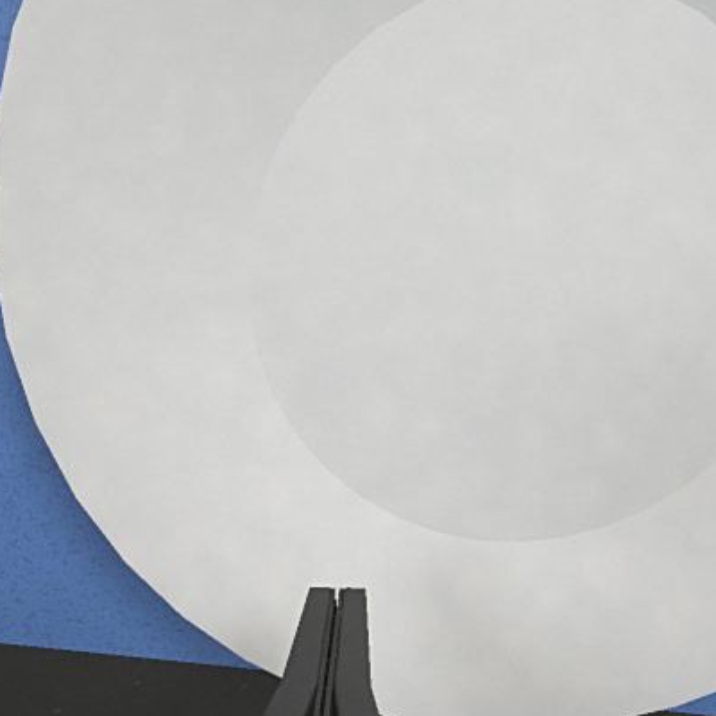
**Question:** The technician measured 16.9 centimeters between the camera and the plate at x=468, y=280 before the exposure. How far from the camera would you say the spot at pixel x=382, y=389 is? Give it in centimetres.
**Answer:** 17.8 centimeters

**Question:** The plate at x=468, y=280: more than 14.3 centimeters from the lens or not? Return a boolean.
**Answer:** true

